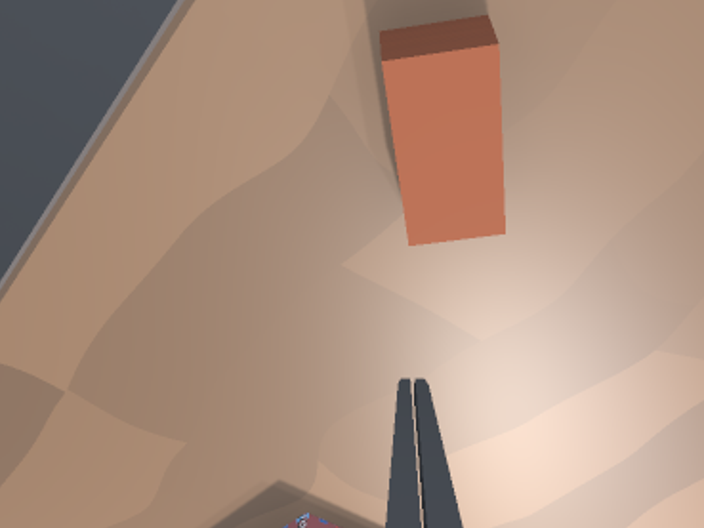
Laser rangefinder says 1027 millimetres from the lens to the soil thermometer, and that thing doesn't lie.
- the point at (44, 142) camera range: 1114 millimetres
